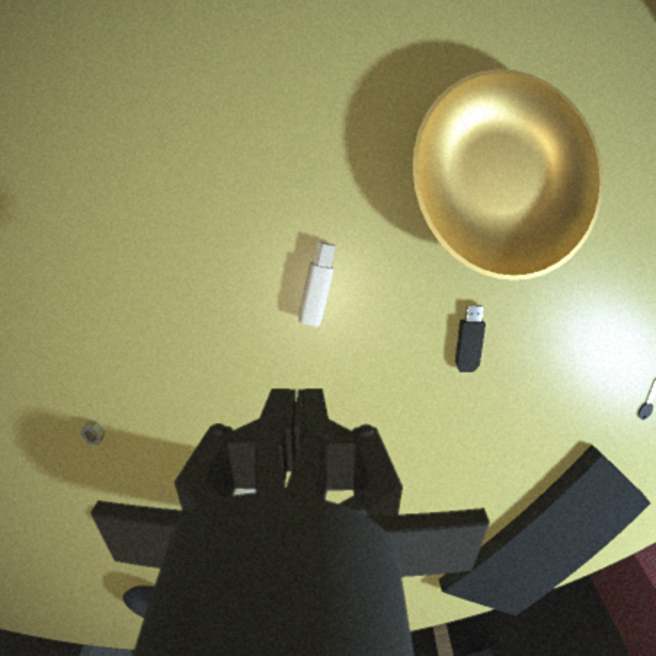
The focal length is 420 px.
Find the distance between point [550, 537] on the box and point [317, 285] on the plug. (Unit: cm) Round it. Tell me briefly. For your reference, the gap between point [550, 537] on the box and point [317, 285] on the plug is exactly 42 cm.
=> Straight line: 42 cm.
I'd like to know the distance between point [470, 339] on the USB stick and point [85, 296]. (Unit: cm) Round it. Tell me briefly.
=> 35 cm
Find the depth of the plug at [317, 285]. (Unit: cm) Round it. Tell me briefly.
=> It's 32 cm away.
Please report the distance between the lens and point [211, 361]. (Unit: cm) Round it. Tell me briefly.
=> That's 36 cm.
